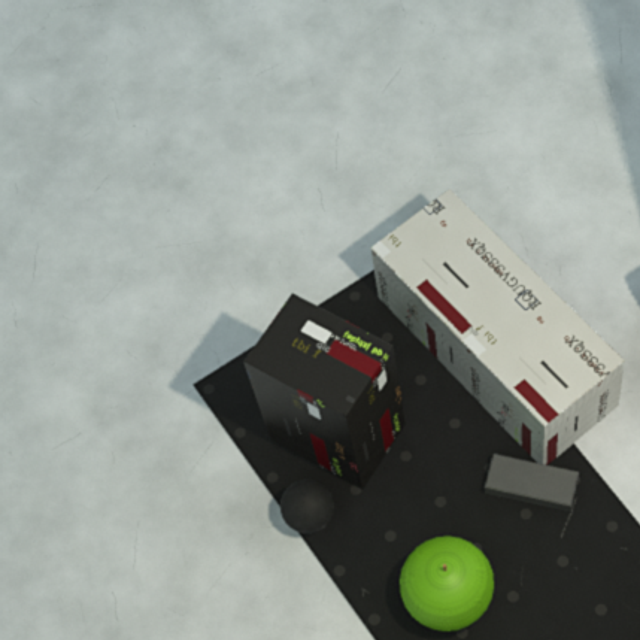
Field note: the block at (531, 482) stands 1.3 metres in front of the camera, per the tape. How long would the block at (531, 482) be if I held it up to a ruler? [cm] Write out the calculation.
Distance from the camera ≈ 130.0 cm (from the question)
Edges: (487, 473), (575, 492)
Size in pixels = √((575 - 487)² + (492 - 473)²) = 90 px
Focal length ≈ 1630 px
Real size = distance from the camera · size in pixels / focal length = 130.0 · 90 / 1630 = 7.2 cm
